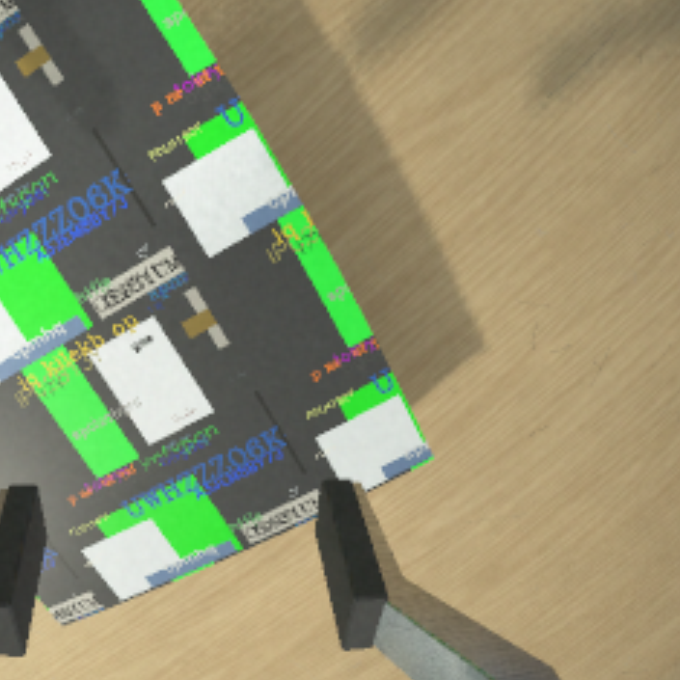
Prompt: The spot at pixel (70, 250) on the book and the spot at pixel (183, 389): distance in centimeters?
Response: 5.3 cm.

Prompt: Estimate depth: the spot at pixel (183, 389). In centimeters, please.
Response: 19.4 cm.

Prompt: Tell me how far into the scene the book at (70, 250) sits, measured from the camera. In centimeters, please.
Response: 17.7 cm.

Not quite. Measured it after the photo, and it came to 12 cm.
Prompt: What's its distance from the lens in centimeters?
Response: 12 cm.

